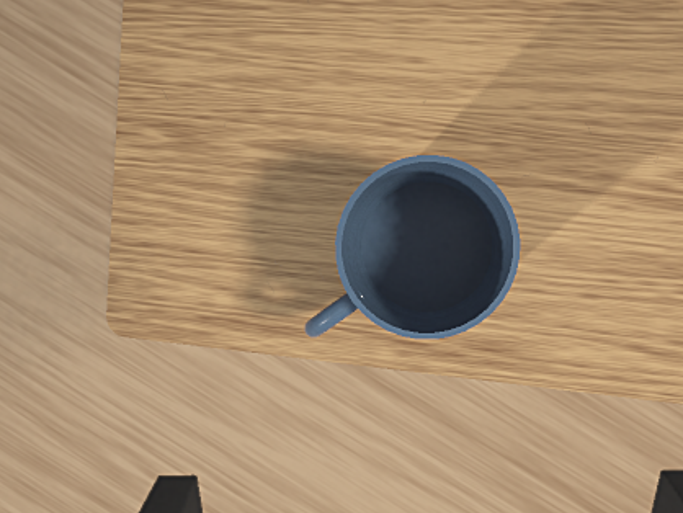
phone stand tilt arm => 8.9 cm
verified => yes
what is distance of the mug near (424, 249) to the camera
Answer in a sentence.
In camera coordinates, the mug near (424, 249) has a depth of 36.1 cm.
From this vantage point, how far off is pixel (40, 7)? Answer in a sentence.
The camera is separated from pixel (40, 7) by 39.9 cm.
